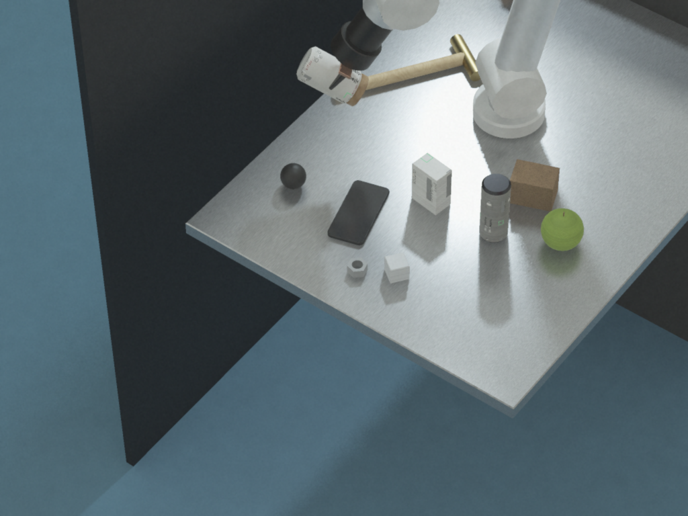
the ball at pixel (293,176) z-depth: 4.44 m
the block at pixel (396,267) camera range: 4.3 m
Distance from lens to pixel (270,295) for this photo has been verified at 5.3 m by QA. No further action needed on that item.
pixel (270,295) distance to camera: 5.3 m
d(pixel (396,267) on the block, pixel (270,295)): 1.07 m
